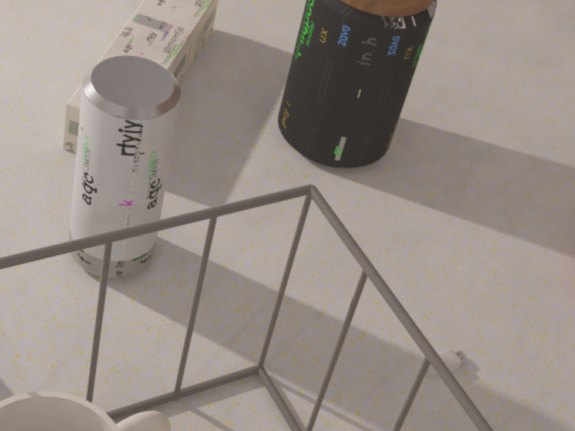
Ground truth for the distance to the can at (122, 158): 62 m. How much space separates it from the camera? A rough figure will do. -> I think there's been a mix-up: it looks like 62 cm, not 62 m.
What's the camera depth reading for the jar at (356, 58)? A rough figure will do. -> about 73 cm
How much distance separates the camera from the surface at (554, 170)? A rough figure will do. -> about 85 cm
